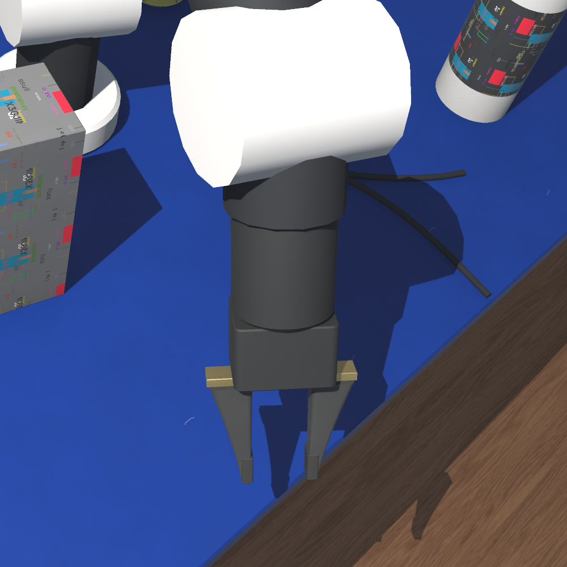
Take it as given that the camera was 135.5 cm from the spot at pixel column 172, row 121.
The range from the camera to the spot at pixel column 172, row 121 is 135.5 cm.
